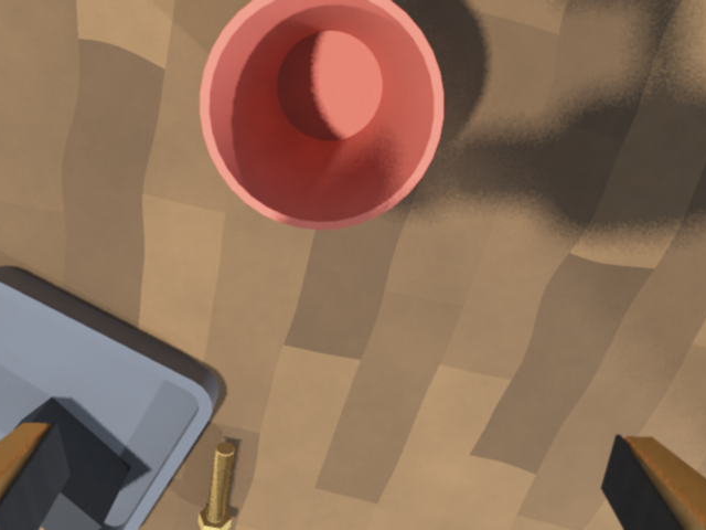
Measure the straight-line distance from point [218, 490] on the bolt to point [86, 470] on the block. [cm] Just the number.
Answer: 8
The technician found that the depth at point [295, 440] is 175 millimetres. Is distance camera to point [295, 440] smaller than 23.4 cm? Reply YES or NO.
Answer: YES.
